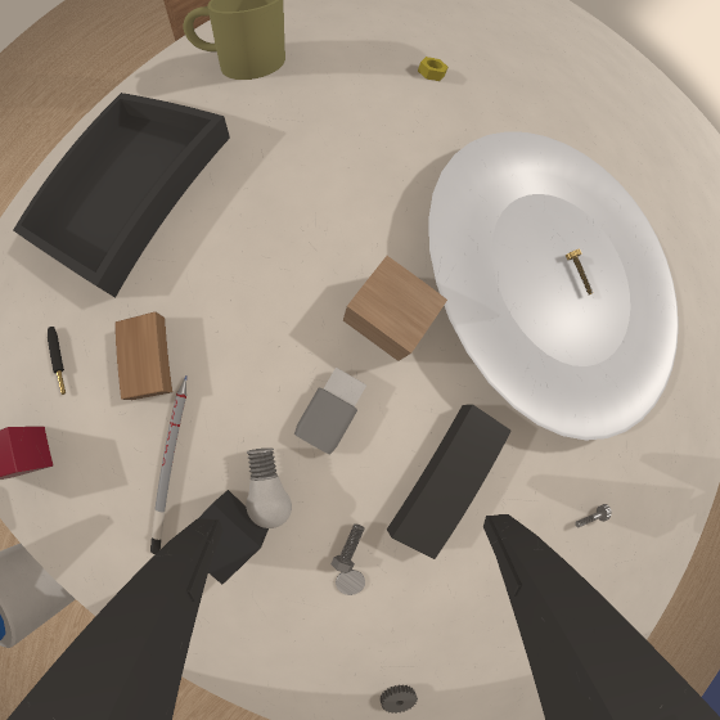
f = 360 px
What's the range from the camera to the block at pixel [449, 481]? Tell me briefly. That's 20.7 cm.
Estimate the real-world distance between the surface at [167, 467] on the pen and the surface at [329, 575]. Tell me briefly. About 12.7 cm apart.
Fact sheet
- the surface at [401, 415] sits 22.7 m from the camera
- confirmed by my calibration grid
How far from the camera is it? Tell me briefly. 22.7 m can't be right. It looks like about 22.7 cm.
